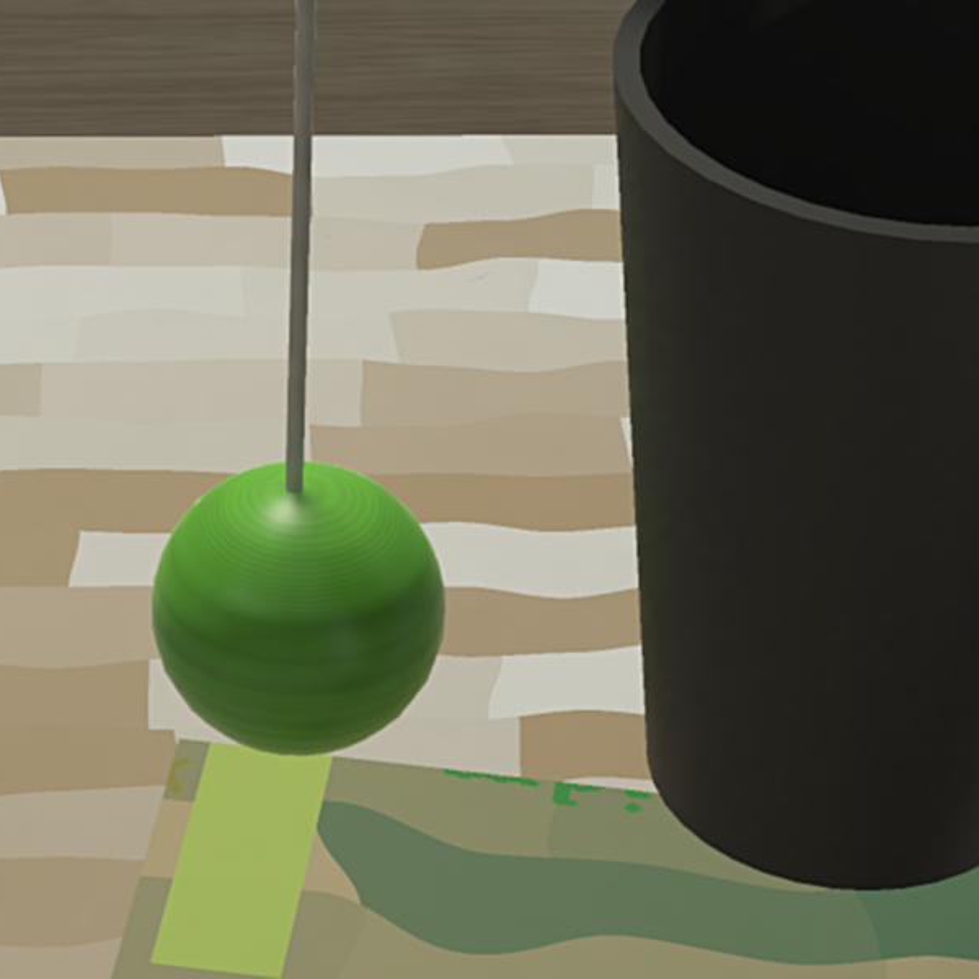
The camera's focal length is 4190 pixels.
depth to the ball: 54.5cm.
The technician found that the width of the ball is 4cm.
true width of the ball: 4cm.
